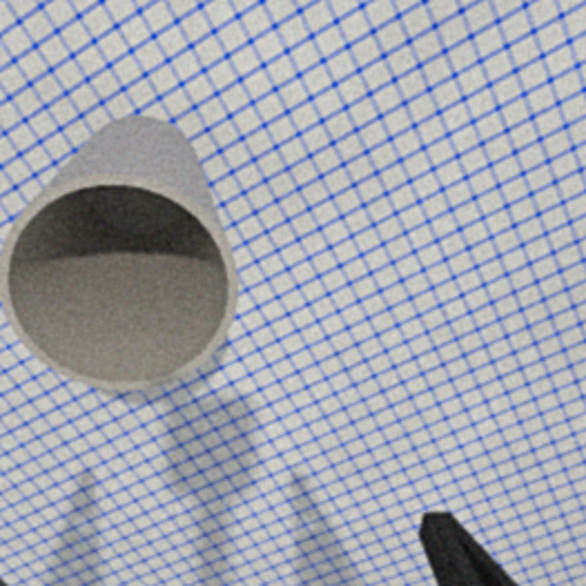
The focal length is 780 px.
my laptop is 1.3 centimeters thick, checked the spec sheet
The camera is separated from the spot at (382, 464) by 39 centimeters.
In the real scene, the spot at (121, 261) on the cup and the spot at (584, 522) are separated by 28 centimeters, point to point.
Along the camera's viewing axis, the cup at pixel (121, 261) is 29 centimeters out.
